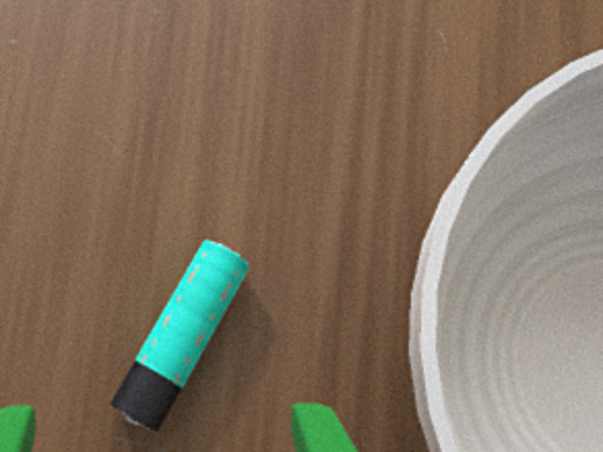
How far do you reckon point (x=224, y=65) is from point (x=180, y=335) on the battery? 0.084 m
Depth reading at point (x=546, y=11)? 0.237 m
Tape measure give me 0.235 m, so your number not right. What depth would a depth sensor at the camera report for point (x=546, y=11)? 0.235 m
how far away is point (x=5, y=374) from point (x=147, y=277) 0.046 m
